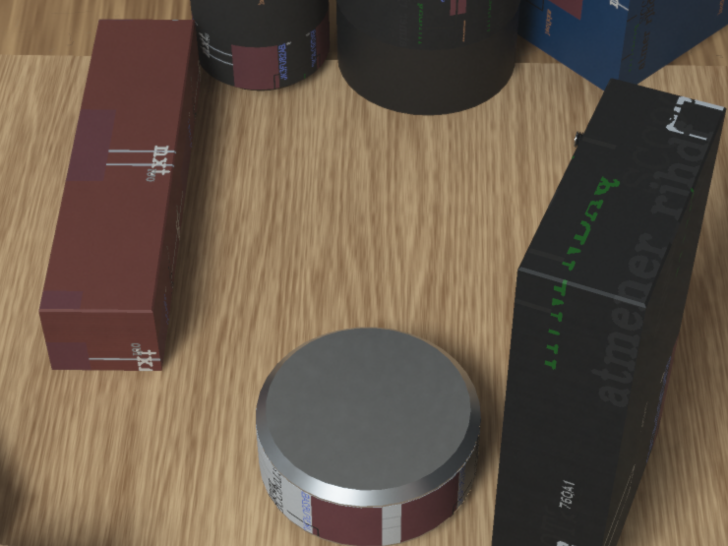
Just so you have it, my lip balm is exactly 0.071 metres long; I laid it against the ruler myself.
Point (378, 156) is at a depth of 0.753 metres.
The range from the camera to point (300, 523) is 0.607 metres.
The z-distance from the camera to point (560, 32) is 0.785 metres.
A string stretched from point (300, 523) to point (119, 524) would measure 0.07 metres.
